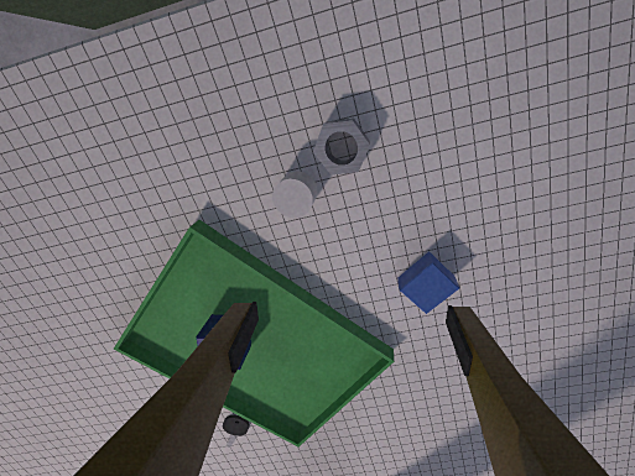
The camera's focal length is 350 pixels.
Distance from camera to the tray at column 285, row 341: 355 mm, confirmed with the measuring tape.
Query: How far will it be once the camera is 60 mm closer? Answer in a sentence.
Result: It works out to 295 mm.
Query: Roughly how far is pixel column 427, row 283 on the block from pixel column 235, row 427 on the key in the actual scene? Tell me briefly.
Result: Straight line: 290 mm.
